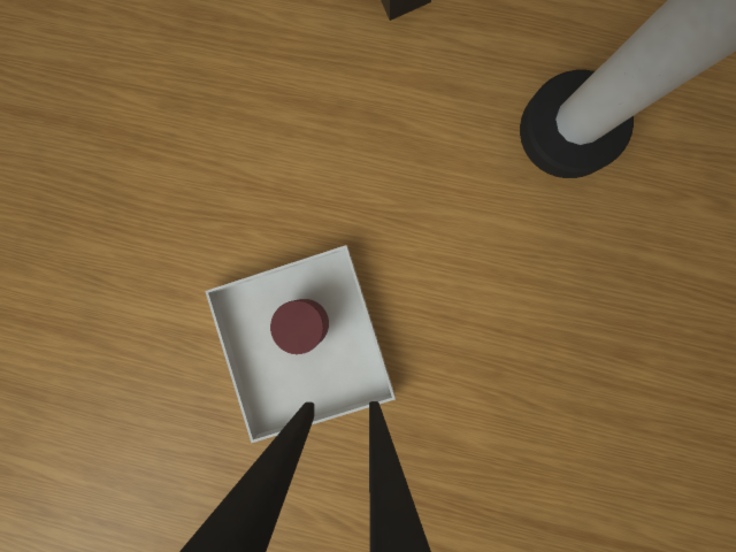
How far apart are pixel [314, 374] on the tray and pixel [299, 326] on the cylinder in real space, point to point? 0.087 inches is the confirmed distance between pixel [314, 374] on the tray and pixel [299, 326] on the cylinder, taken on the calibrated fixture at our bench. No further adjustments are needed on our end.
That 0.087 inches doesn't fit this picture. I'd estimate 2 inches.
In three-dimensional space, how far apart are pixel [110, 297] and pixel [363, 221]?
about 10 inches
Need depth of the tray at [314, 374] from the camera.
about 13 inches
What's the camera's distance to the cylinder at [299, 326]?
about 12 inches
